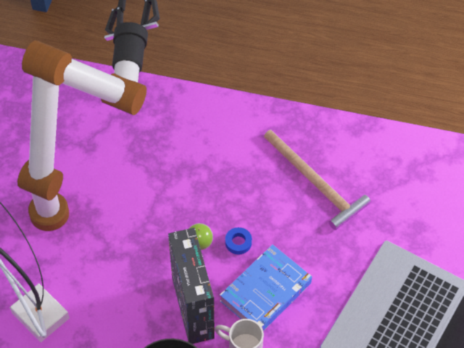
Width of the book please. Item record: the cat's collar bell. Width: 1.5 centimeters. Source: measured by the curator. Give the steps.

Depth ≈ 238.6 cm
Edge pixels: (246, 269), (285, 308)
Size in pixels = √((285 − 246)² + (308 − 269)²) = 55 px
Focal length ≈ 1080 px
True size = depth × size in pixels / focal length = 238.6 × 55 / 1080 = 12.2 cm
